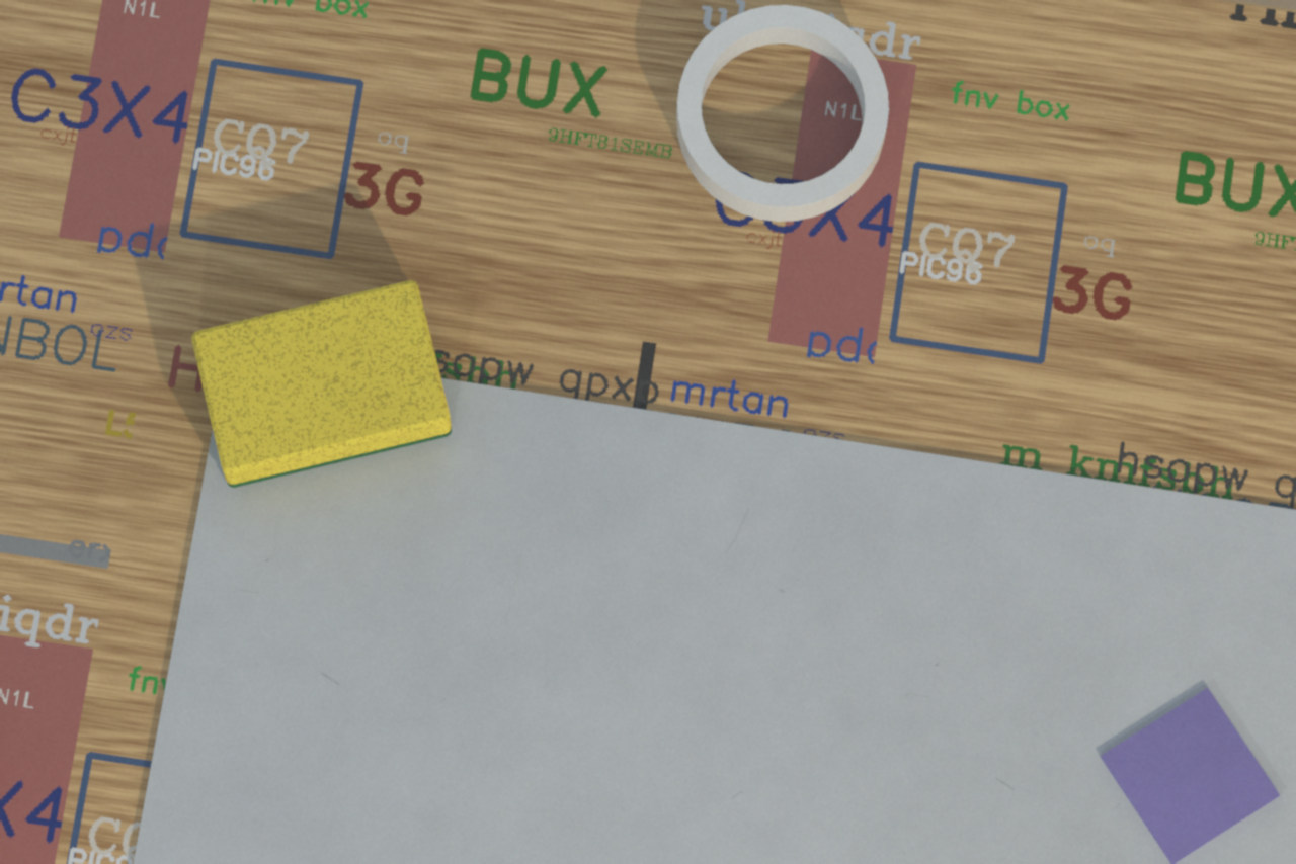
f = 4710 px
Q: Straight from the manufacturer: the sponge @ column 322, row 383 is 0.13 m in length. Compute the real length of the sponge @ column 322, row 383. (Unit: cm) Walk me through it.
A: Real size = 13.0 cm (from the question)
Answer: 13.0 cm
